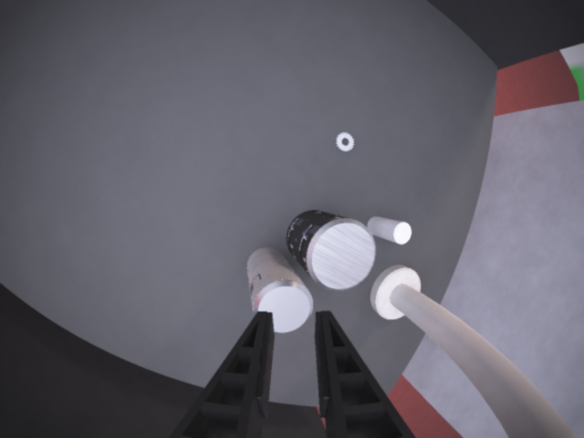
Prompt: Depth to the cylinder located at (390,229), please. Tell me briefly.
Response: Close to 303 mm.

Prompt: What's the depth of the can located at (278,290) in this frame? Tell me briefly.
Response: Approximately 203 mm.

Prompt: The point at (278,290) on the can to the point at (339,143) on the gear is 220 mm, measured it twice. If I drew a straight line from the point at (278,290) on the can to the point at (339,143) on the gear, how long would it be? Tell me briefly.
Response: I get 220 mm.

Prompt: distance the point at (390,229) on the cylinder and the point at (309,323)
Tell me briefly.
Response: It comes to 184 mm.

